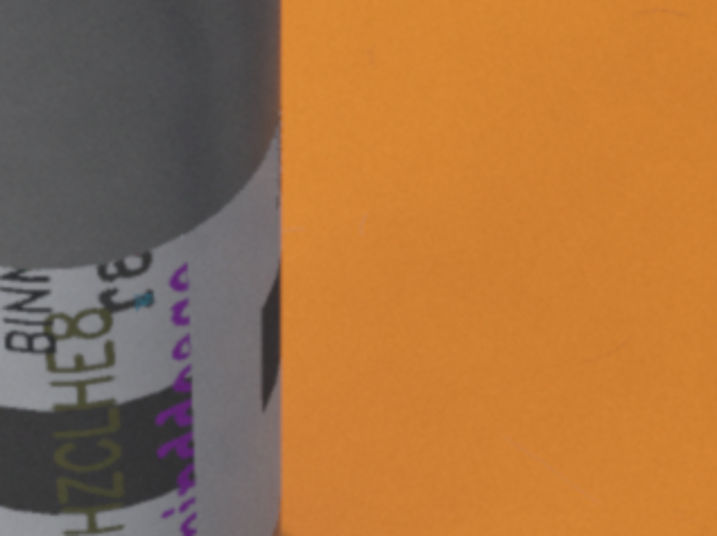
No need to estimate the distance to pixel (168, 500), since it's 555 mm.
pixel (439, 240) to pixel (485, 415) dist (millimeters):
49
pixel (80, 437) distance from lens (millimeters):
533
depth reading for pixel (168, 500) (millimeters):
555
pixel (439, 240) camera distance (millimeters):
702
